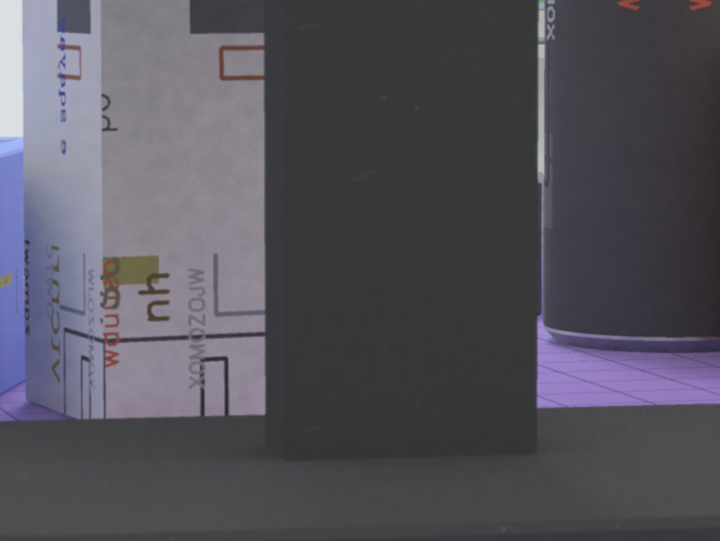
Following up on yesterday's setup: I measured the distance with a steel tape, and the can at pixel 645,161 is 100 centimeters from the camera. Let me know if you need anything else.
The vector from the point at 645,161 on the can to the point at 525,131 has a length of 27.5 centimeters.
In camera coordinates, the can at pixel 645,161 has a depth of 100 centimeters.
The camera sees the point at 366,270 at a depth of 72.5 centimeters.
